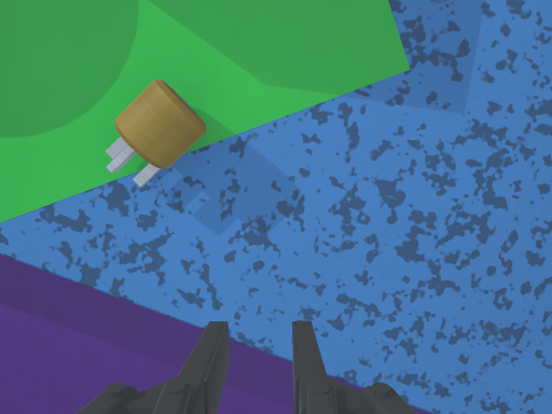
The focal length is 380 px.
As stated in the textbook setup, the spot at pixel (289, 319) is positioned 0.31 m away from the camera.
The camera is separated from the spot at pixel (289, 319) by 0.31 m.
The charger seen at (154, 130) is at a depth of 0.25 m.
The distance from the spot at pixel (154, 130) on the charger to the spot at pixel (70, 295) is 1.35 m.
